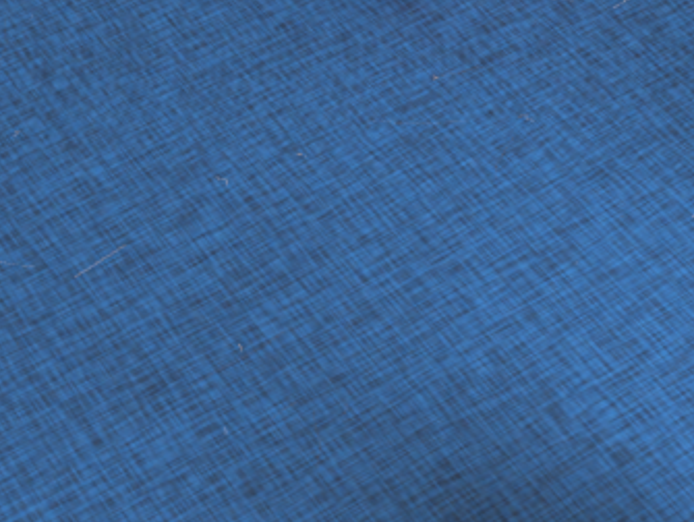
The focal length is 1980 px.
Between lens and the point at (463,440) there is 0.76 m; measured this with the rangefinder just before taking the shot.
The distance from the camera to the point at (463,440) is 0.76 m.
